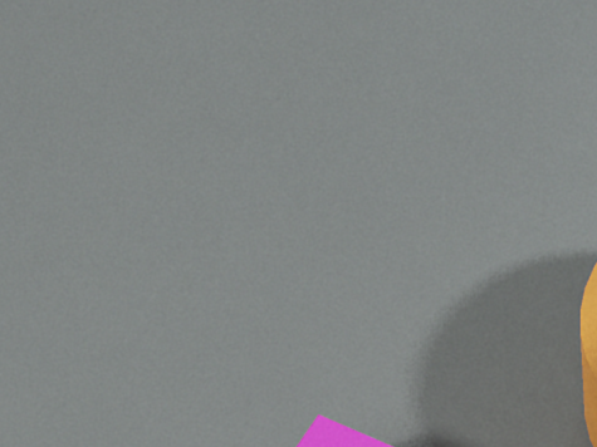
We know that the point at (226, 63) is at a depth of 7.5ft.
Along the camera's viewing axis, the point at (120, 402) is 7.2ft out.
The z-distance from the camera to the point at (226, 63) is 7.5ft.
